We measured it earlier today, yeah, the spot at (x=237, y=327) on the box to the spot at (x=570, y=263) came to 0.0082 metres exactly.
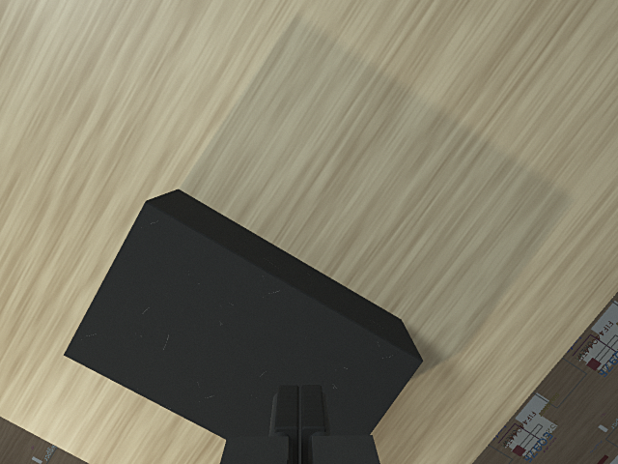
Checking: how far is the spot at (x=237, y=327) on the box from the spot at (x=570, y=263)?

That 0.0082 metres doesn't fit this picture. I'd estimate 0.246 metres.

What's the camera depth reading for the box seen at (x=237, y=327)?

0.257 metres.

